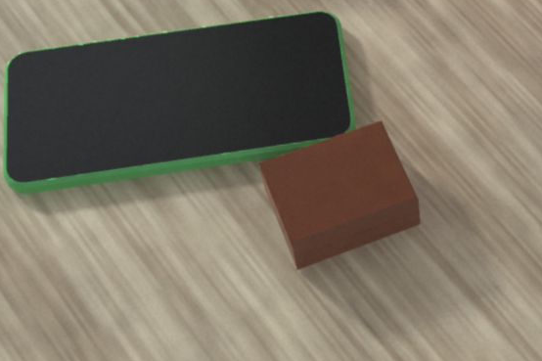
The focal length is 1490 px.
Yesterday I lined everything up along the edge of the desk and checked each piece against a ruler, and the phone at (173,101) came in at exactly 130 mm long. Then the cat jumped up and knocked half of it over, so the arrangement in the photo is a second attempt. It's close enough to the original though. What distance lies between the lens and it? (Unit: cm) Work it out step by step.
True size ≈ 13.0 cm (from the question)
Edges: (4, 125), (347, 75)
Size in the image = √((347 - 4)² + (125 - 75)²) = 347 px
Distance = focal length × true size / size in the image = 1490 × 13.0 / 347 = 55.8 cm
